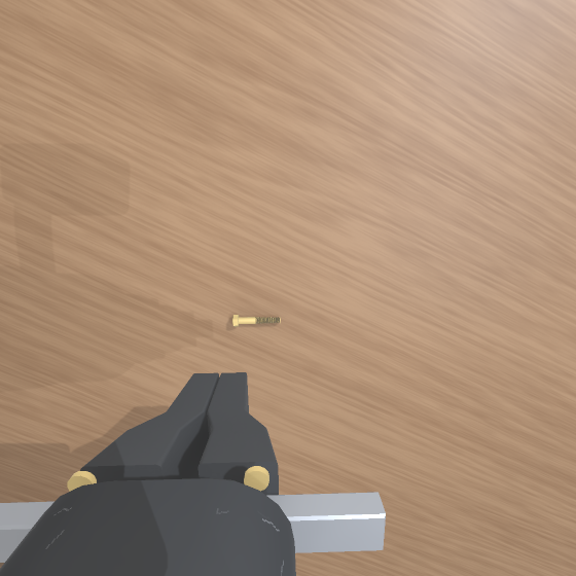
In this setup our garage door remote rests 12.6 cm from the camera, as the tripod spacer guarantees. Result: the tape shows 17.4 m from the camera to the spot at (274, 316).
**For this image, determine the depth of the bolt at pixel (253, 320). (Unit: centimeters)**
approx. 16.9 cm

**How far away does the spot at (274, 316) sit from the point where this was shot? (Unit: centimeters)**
Roughly 17.4 cm. The 17.4 m figure must have the wrong number or unit.

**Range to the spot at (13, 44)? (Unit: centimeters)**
approx. 14.1 cm

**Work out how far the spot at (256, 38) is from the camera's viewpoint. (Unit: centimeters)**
approx. 14.2 cm

